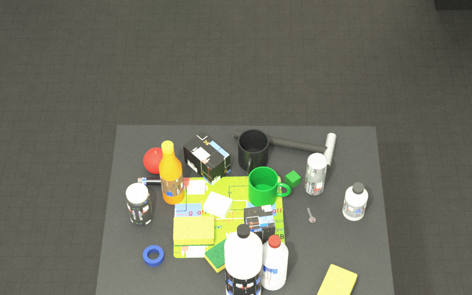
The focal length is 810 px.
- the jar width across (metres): 0.06
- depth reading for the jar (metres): 2.08
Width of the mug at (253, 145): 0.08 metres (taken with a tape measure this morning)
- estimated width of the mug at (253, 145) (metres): 0.08
